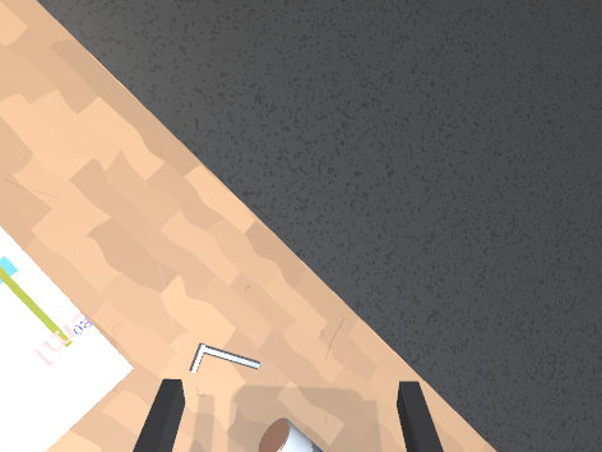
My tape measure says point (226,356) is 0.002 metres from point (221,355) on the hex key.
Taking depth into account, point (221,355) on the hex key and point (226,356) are 0.002 metres apart.
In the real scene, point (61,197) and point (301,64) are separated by 0.109 metres, point to point.
